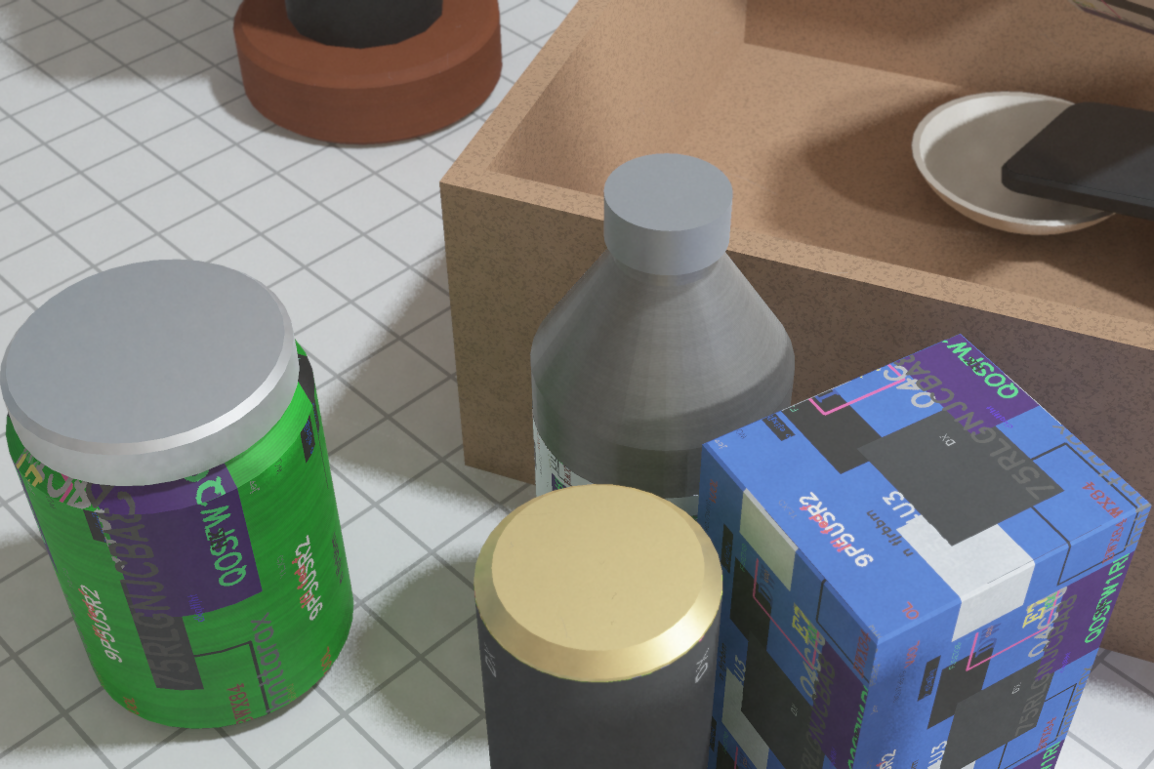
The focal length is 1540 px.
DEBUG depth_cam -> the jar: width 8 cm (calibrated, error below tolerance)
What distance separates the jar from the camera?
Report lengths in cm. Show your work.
True size ≈ 8.0 cm, as given
Edge pixels: (46, 546), (324, 439)
Apparent size = sqrt((324 - 46)^2 + (546 - 439)^2) = 298 px
Distance = focal length * true size / apparent size = 1540 * 8.0 / 298 = 41.3 cm
